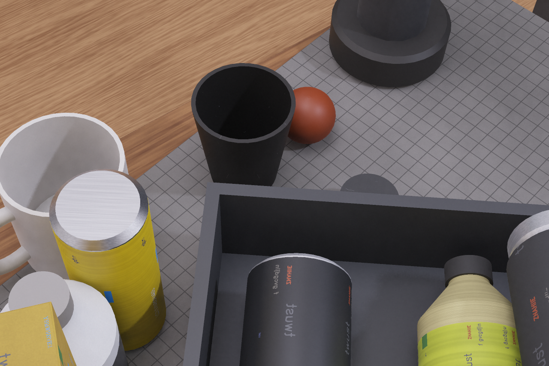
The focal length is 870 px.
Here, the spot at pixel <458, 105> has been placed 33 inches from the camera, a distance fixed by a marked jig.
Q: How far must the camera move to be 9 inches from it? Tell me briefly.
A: It works out to 24 inches.
